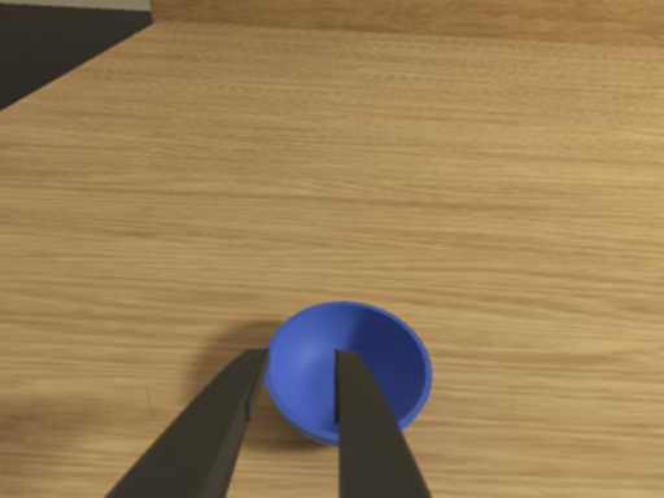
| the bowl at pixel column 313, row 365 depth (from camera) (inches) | 9 |
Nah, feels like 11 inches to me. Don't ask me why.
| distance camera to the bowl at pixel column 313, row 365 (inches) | 9 |
